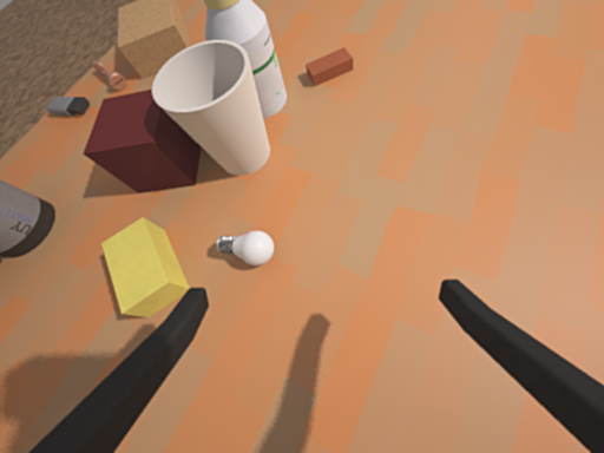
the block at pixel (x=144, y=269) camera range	19.7 cm
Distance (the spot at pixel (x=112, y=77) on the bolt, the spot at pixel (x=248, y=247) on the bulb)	30.7 cm
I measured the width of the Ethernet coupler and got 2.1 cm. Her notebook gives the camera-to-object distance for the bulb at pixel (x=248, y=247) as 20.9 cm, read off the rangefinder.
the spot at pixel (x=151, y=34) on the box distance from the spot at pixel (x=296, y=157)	25.7 cm
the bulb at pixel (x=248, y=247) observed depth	20.9 cm
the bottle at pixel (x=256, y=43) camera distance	23.4 cm
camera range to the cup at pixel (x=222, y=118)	19.8 cm
